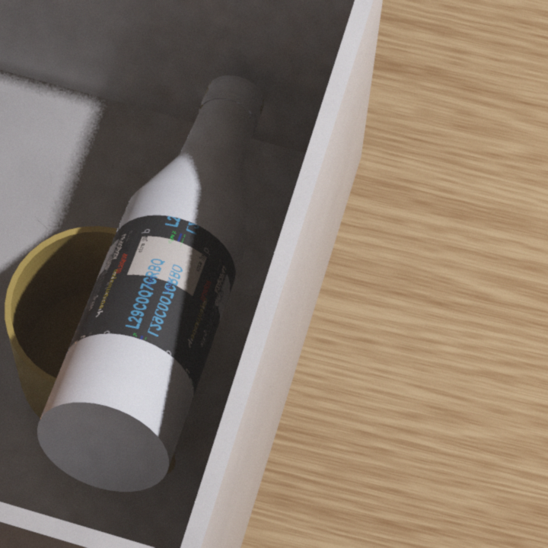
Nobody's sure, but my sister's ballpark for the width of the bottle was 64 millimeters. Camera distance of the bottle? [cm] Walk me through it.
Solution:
True size ≈ 5.9 cm
Edge pixels: (105, 259), (226, 302)
Size in the image = √((226 − 105)² + (302 − 259)²) = 128 px
Focal length ≈ 2220 px
Depth = focal length × true size ÷ size in the image = 2220 × 5.9 ÷ 128 = 102.3 cm
